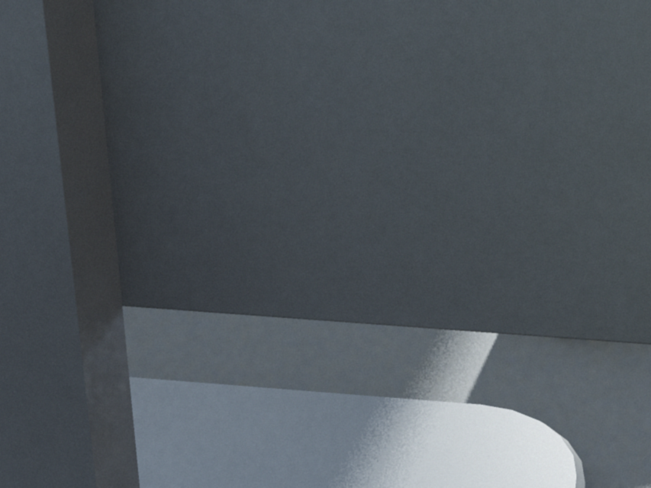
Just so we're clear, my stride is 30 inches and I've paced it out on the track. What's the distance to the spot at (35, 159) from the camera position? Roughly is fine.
12 inches.
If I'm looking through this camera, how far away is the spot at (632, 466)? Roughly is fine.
The camera is 18 inches from the spot at (632, 466).
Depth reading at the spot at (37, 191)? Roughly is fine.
13 inches from the camera.
